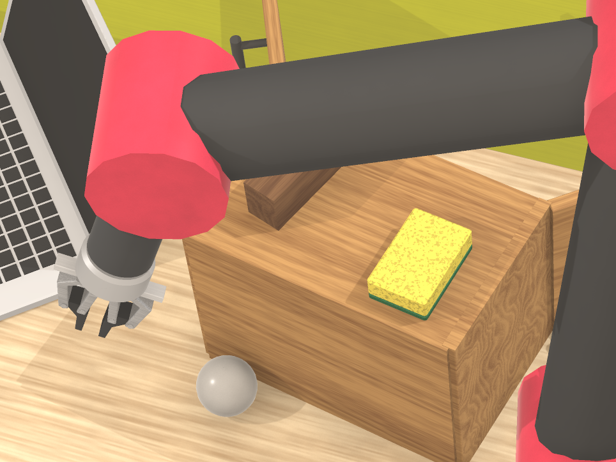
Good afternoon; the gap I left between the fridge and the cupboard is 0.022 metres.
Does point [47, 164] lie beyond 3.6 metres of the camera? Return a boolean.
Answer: false
